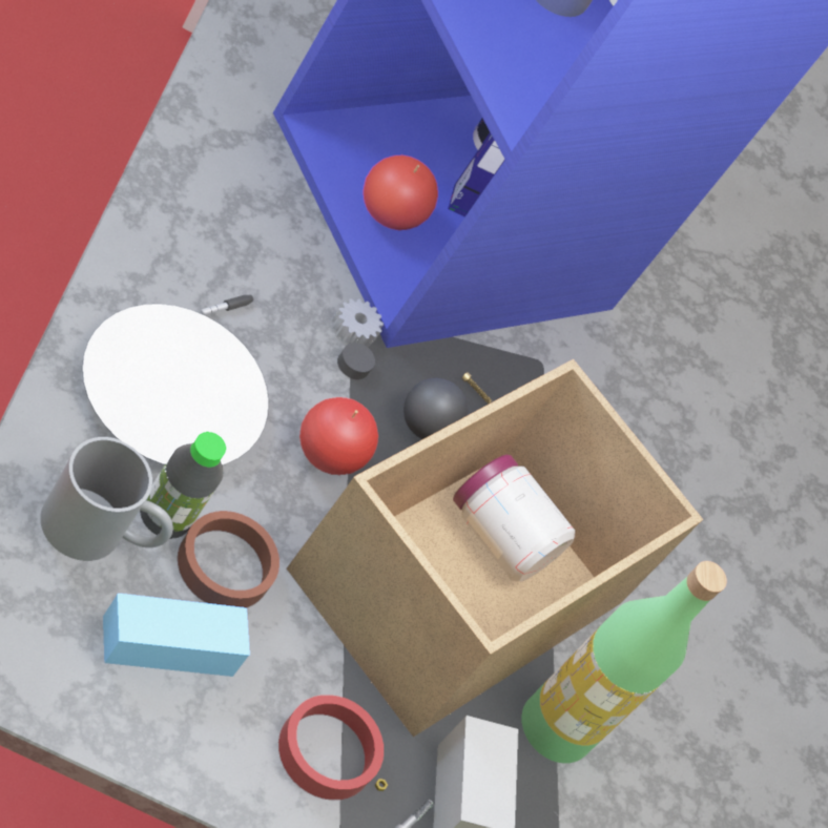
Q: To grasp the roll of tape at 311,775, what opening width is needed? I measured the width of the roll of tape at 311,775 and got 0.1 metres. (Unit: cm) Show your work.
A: Physical size = 10.0 cm (from the question)
No estimate is needed, so the answer is 10.0 cm.
